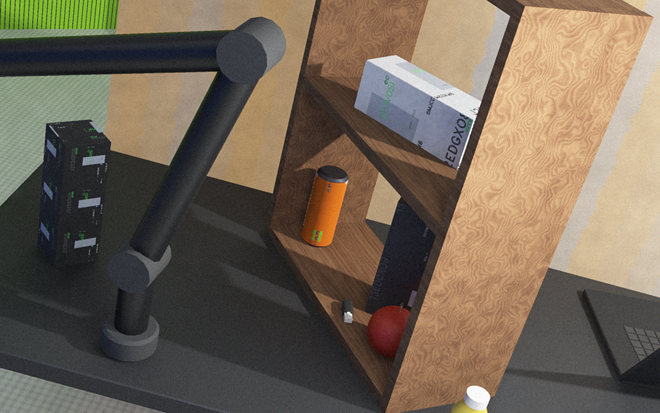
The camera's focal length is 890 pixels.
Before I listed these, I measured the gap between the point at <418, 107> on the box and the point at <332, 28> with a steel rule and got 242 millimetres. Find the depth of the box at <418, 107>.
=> 1384 millimetres
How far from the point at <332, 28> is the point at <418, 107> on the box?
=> 242 millimetres
